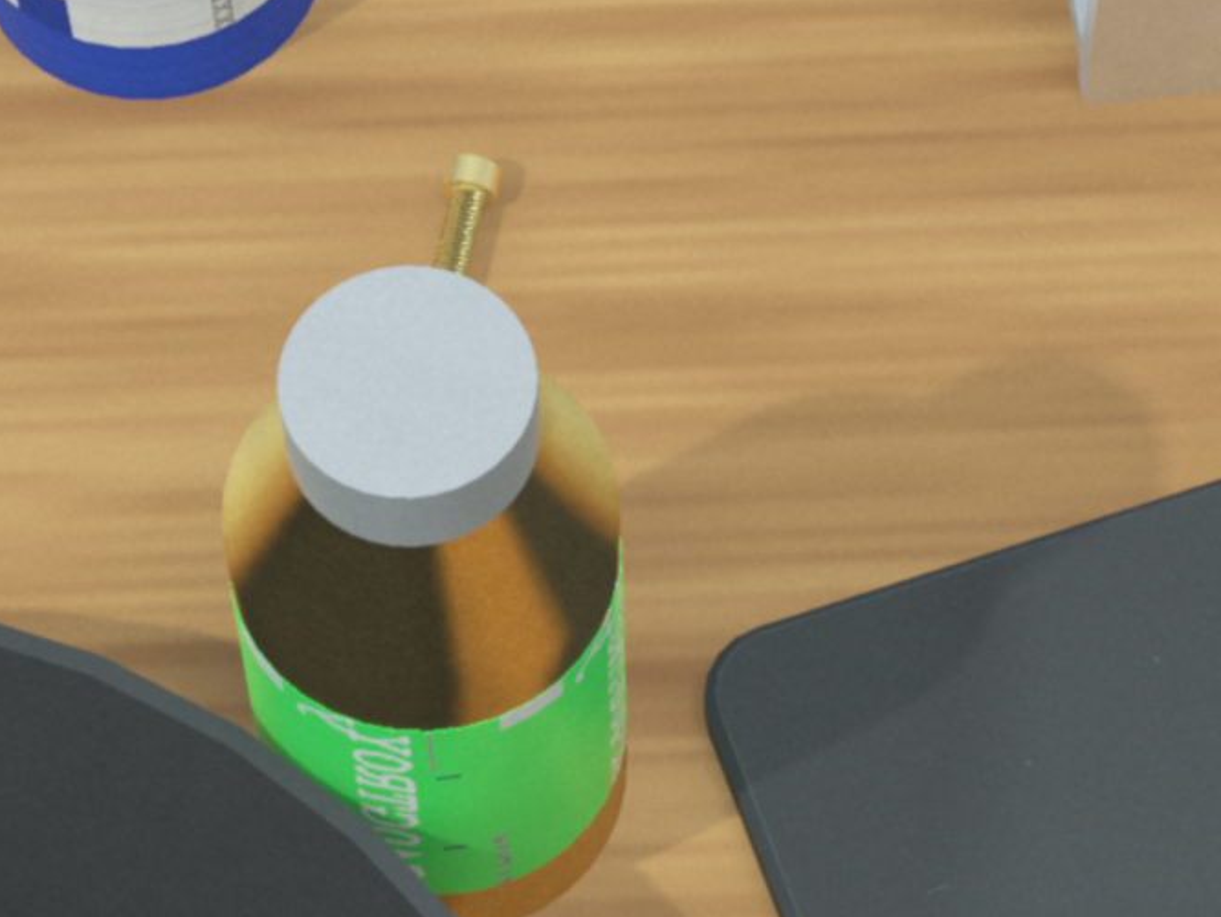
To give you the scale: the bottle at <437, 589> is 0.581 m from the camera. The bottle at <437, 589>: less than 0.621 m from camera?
Yes.
